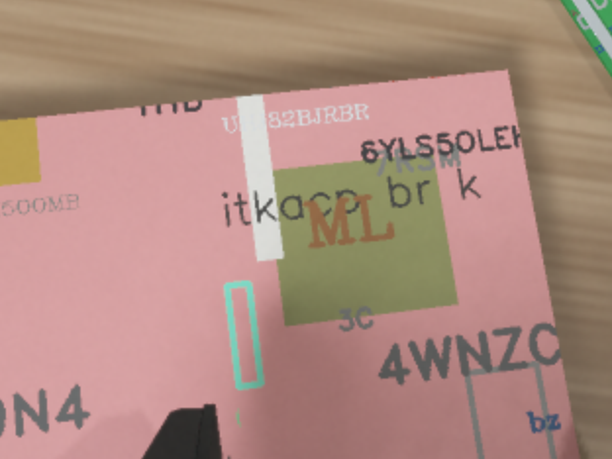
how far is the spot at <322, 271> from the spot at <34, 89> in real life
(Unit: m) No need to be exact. 0.06
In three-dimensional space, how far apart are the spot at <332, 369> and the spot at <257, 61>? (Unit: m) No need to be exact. 0.06
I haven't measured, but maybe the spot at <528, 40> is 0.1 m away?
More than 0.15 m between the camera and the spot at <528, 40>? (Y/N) Y
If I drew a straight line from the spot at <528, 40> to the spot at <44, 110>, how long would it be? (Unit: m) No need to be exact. 0.08
